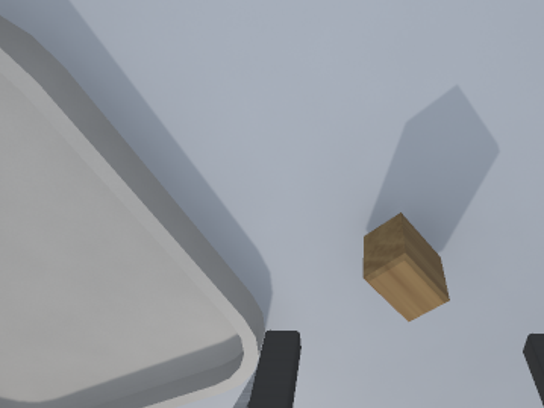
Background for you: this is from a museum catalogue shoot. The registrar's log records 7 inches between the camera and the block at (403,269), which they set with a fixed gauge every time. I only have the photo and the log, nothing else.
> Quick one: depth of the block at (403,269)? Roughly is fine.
7 inches
